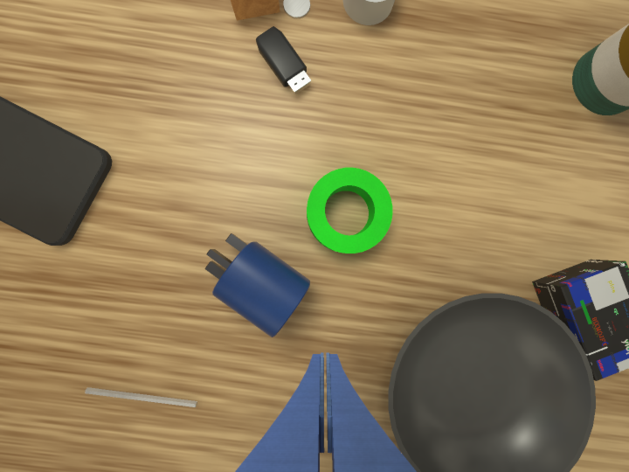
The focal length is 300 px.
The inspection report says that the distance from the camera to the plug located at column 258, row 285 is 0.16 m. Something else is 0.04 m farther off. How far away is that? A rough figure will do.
That comes to 0.2 m.

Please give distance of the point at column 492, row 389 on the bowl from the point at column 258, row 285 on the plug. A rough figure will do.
Straight line: 0.17 m.

